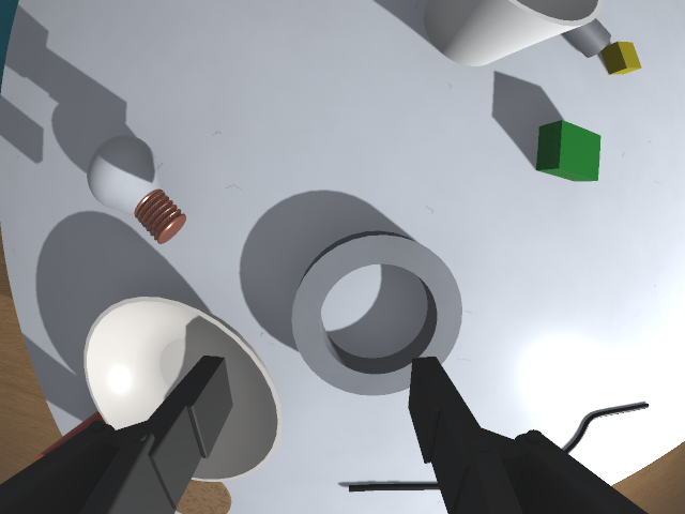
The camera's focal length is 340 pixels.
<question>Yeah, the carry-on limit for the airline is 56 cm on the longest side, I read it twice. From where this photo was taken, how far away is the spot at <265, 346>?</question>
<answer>Roughly 23.6 cm.</answer>
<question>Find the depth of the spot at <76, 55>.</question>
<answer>Roughly 18.8 cm.</answer>
